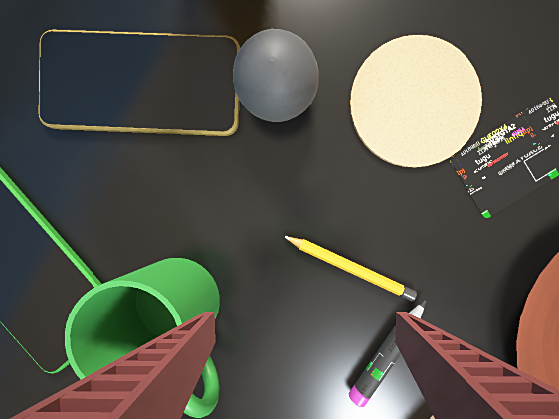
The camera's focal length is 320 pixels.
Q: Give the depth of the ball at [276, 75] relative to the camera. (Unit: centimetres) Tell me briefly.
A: Approximately 19 centimetres.
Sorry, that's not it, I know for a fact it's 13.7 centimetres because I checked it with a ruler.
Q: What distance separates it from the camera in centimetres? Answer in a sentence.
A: That's 13.7 centimetres.
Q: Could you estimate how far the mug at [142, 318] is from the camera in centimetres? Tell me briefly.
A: 18.1 centimetres.
